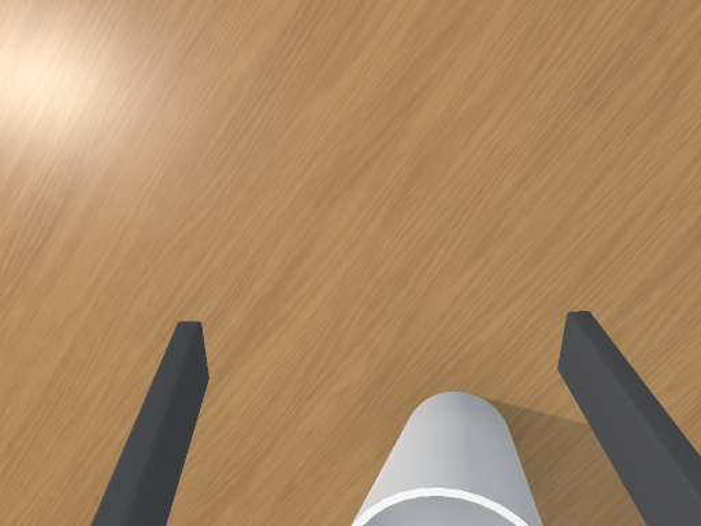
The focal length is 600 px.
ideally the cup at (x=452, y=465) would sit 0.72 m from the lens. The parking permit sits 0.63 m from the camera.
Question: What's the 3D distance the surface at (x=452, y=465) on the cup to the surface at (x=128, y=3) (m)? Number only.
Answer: 0.276

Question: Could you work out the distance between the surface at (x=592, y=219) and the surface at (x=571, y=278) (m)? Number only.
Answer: 0.03

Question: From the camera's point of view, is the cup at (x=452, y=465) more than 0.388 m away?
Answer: no

